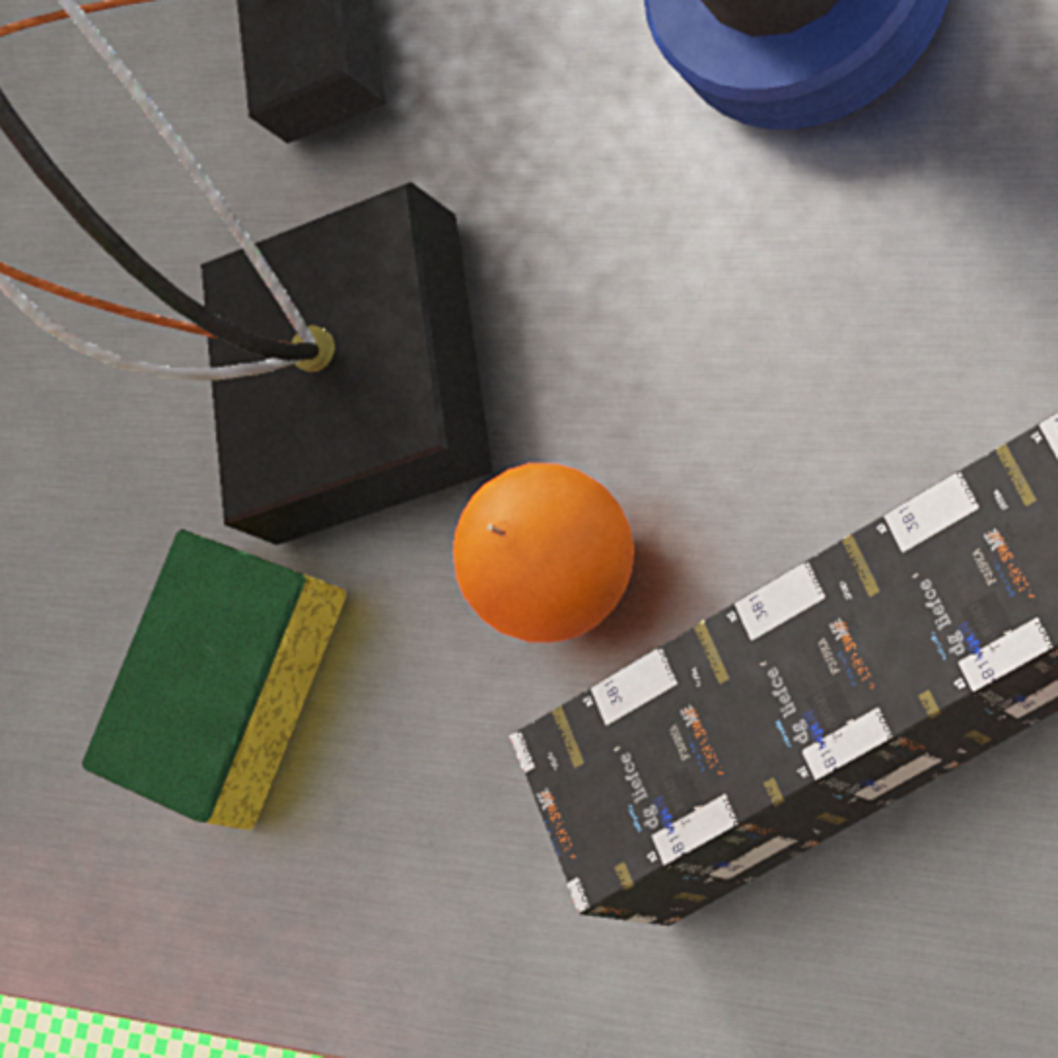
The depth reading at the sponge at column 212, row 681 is 81.5 cm.
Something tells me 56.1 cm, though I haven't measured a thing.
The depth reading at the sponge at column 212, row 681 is 81.5 cm.
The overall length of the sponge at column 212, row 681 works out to 11.1 cm.
